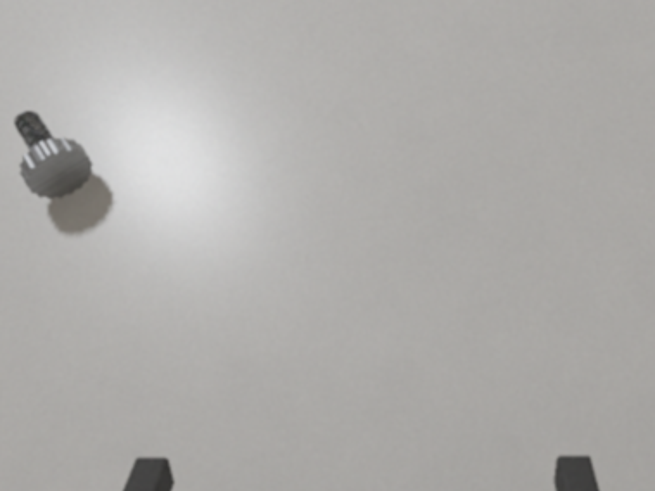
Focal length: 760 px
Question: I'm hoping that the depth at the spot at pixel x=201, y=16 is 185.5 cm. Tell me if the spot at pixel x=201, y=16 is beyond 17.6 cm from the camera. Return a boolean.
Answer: true

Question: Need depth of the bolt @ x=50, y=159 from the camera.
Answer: ~22.6 cm

